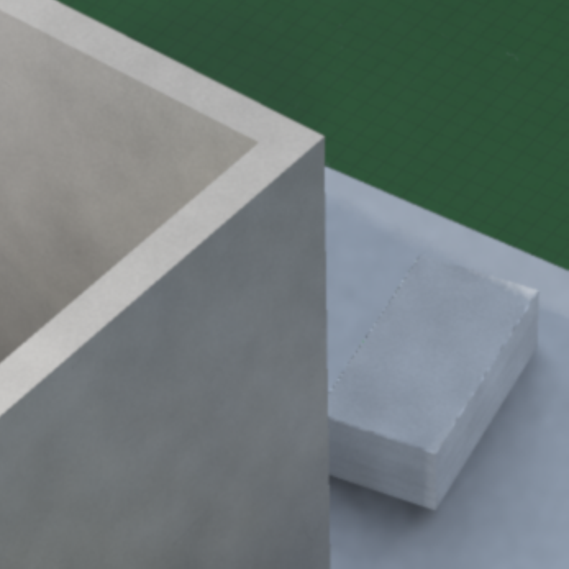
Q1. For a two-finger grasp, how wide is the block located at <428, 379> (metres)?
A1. 0.04 metres

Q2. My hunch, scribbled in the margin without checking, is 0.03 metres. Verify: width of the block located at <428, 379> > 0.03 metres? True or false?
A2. True

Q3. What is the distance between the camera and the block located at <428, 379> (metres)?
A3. 1.21 metres

